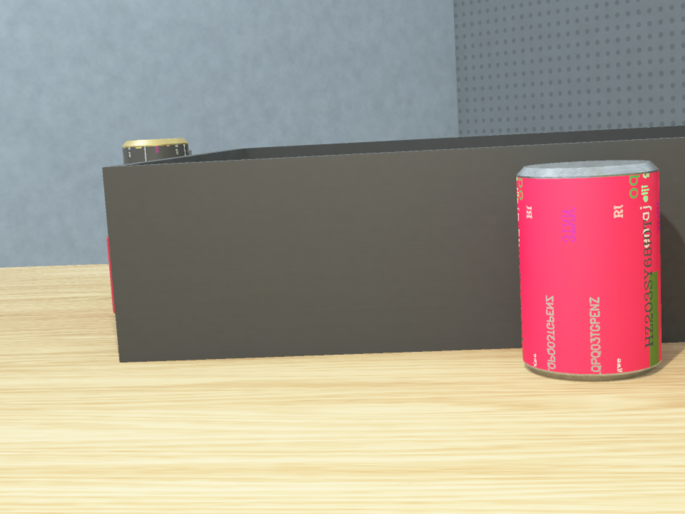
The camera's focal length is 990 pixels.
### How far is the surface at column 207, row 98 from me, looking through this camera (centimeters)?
420.2 centimeters

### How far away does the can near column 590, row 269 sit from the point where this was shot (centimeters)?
49.3 centimeters

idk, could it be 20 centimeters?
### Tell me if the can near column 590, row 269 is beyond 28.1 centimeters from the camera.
Yes

